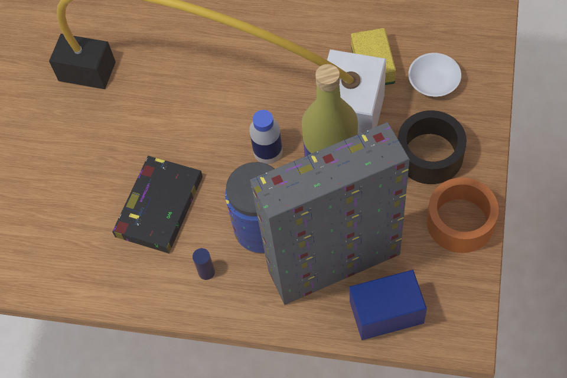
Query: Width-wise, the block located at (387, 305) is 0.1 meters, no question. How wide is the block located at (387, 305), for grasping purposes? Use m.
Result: 0.1 meters
